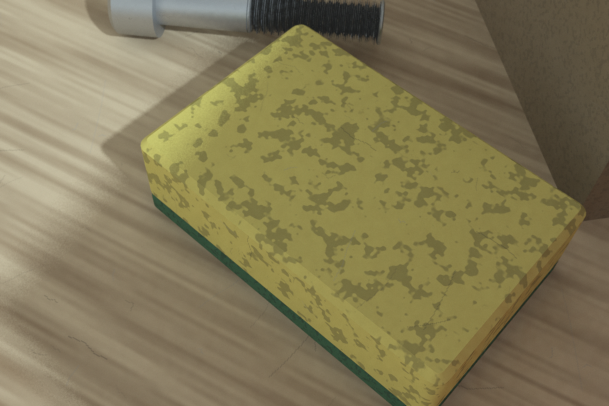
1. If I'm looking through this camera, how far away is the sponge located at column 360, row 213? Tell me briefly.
It's about 7.9 inches away.
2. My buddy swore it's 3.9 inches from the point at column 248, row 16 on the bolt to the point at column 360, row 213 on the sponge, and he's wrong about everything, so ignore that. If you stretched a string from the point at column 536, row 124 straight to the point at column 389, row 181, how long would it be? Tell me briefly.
About 2.9 inches, straight-line.
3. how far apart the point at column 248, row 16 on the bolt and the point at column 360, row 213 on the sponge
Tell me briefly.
I get 3.8 inches.
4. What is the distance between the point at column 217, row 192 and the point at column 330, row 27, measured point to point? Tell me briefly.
The distance is about 3.6 inches.
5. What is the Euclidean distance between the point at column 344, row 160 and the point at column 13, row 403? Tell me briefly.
It comes to 4.3 inches.
